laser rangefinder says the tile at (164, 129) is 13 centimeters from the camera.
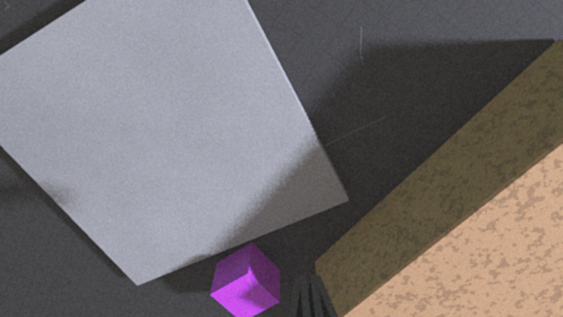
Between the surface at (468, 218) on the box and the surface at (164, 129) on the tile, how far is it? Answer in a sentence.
Between the surface at (164, 129) on the tile and the surface at (468, 218) on the box, the distance is 10 centimeters.
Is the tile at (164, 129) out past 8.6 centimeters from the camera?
yes
